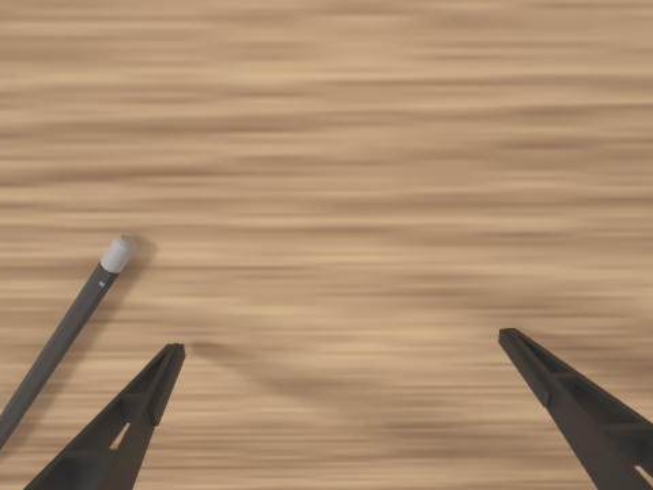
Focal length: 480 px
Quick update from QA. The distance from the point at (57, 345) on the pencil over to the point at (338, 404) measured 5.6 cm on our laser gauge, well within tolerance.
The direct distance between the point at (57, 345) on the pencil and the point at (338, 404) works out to 5.6 cm.
